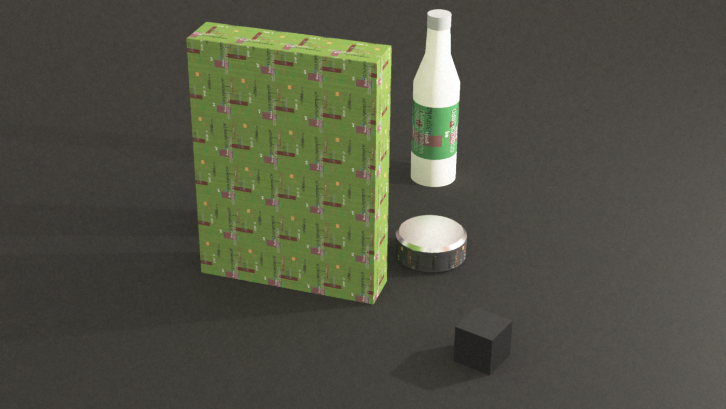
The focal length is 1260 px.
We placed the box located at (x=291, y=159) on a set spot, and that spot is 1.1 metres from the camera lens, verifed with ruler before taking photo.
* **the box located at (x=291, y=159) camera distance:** 1.1 metres
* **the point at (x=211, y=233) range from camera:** 1.2 metres
